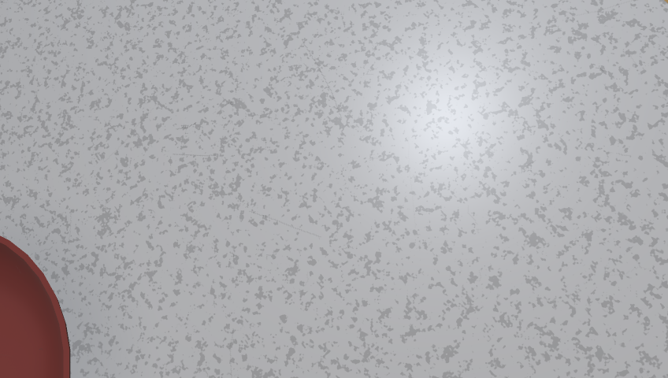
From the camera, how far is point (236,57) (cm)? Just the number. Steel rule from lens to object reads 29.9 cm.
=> 29.9
